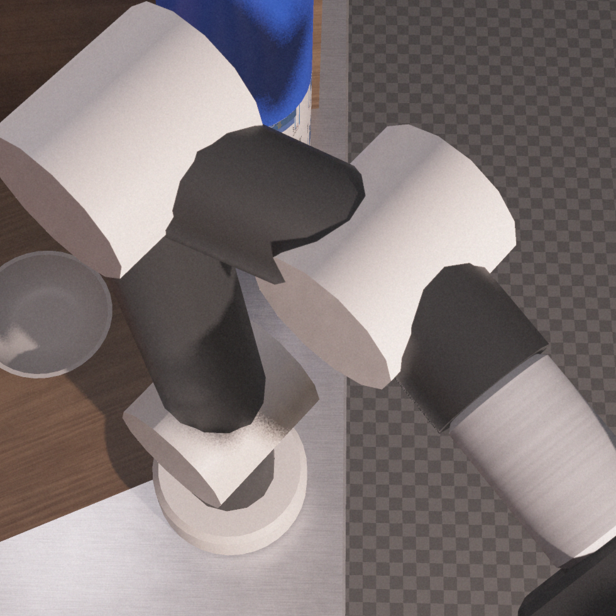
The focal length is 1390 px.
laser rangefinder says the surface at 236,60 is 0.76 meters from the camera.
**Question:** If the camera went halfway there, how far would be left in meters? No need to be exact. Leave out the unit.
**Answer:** 0.38

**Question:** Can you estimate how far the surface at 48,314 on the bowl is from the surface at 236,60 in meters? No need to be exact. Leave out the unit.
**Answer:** 0.27

